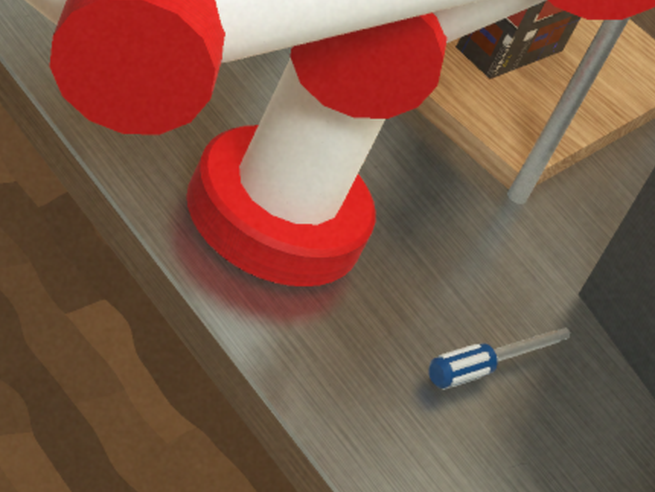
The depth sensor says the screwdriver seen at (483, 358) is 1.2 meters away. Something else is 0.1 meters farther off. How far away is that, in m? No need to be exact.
1.3 meters
